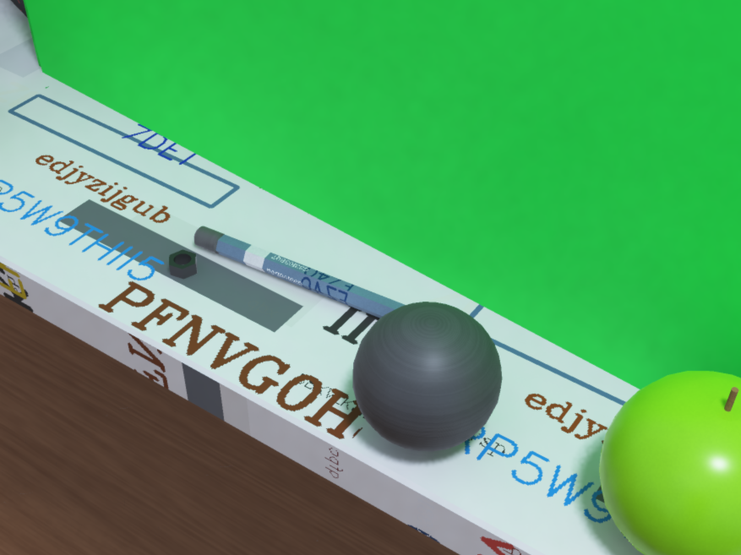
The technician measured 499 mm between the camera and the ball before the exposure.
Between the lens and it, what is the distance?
The ball has a depth from the camera of 499 mm.

